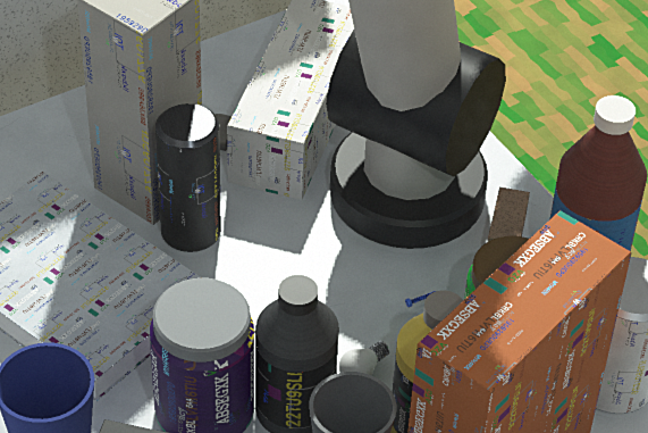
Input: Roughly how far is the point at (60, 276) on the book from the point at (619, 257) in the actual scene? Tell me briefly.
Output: About 48.3 centimeters apart.
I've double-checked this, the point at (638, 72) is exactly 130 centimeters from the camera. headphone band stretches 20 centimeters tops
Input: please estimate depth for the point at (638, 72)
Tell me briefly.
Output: 130 centimeters.
